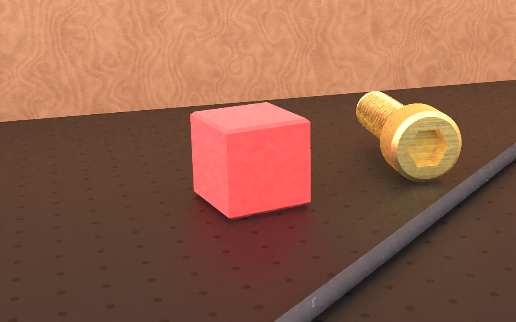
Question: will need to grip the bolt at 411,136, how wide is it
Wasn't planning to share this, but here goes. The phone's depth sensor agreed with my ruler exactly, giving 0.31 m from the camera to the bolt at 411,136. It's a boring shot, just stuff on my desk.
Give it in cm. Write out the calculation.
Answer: Distance ≈ 31.0 cm, as given
Opposite edges: (389, 163), (423, 103)
Apparent size = √((423 − 389)² + (163 − 103)²) = 69 px
Focal length ≈ 750 px
Real size = distance × apparent size / focal length = 31.0 × 69 / 750 = 2.9 cm
